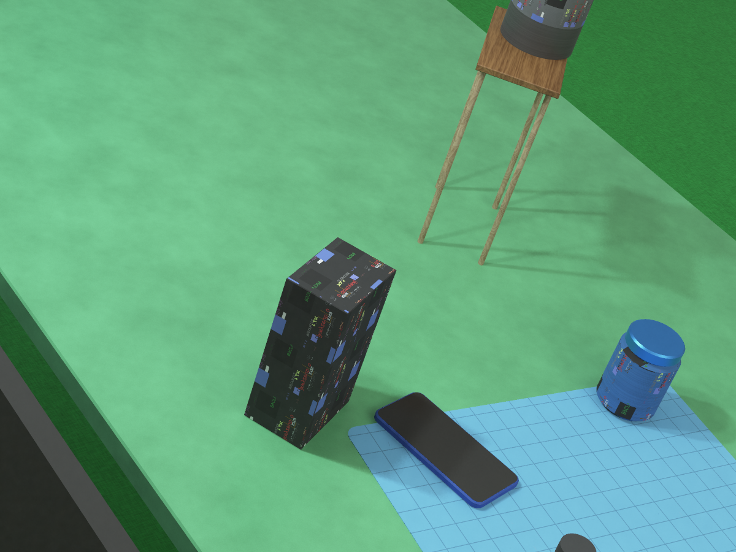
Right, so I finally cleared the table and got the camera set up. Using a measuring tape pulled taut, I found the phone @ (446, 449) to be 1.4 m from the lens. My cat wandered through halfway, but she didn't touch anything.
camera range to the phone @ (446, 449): 1.4 m
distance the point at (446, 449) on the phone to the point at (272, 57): 0.75 m
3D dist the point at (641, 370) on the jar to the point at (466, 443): 0.21 m
